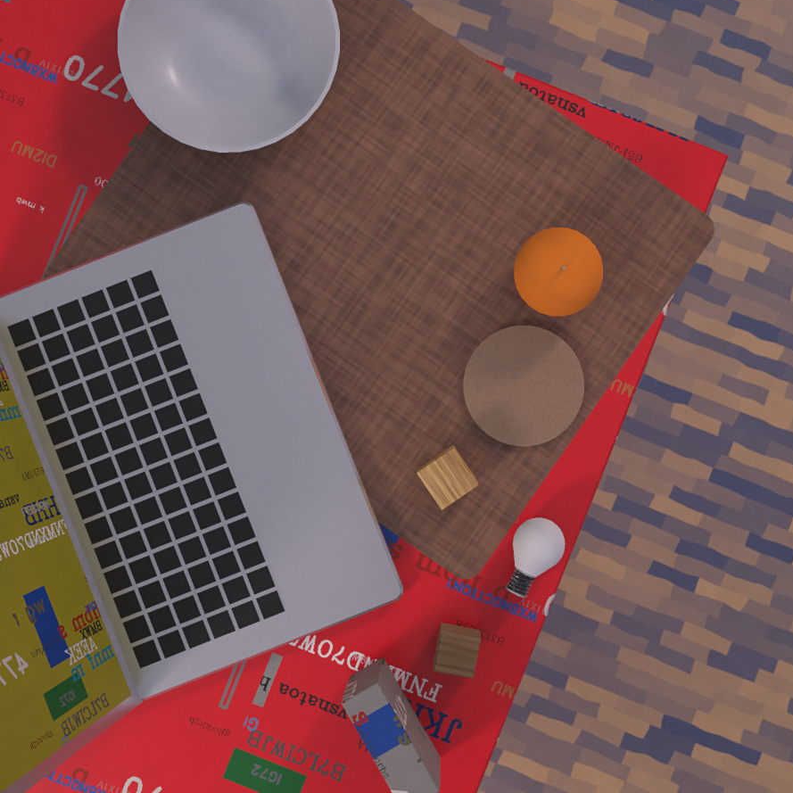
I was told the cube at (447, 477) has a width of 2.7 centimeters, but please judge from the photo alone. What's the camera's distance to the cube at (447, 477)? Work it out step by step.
Real size ≈ 3.1 cm
Endpoints: (429, 490), (466, 465)
Apparent size = √((466 - 429)² + (490 - 465)²) = 45 px
Focal length ≈ 1190 px
Depth = focal length × real size / apparent size = 1190 × 3.1 / 45 = 82.0 cm
